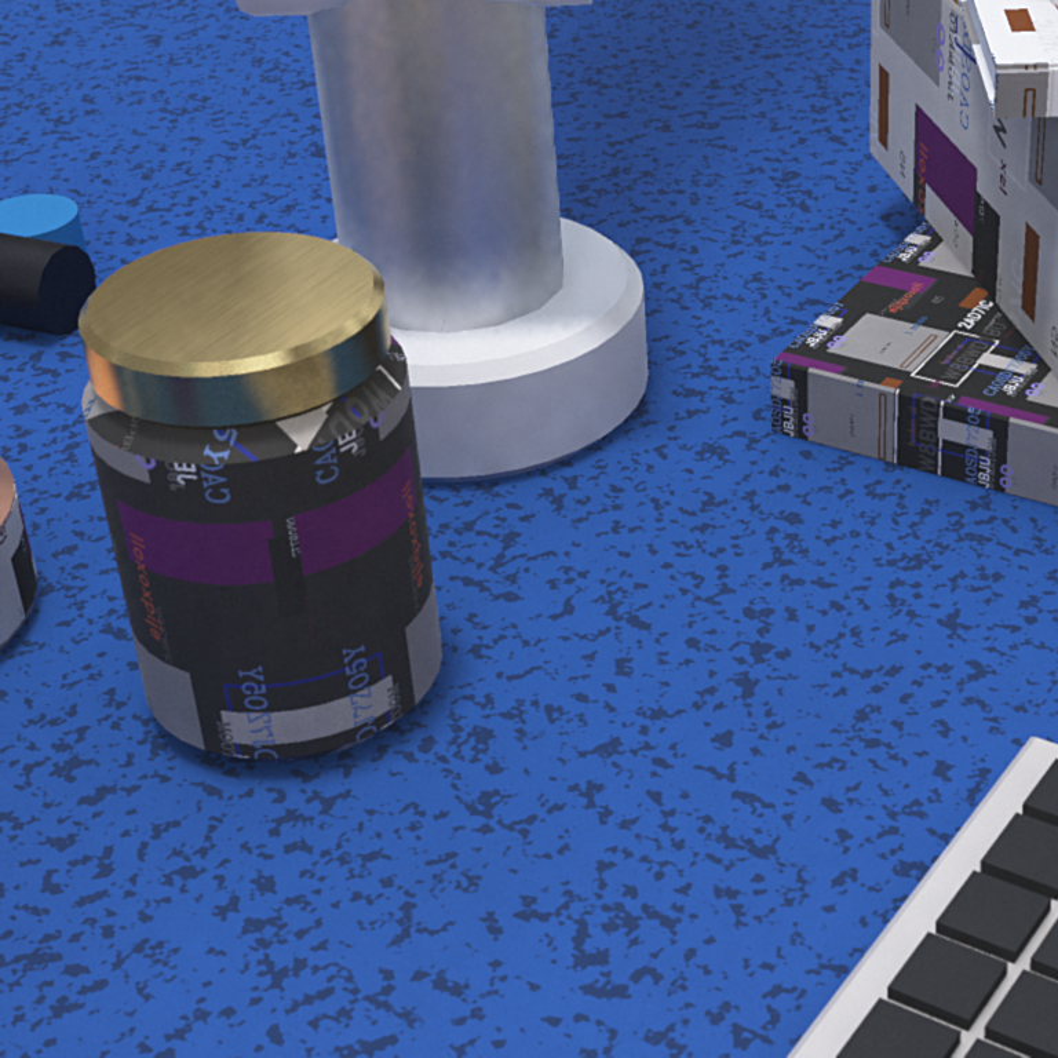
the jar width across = 65 mm
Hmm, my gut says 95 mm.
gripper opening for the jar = 65 mm
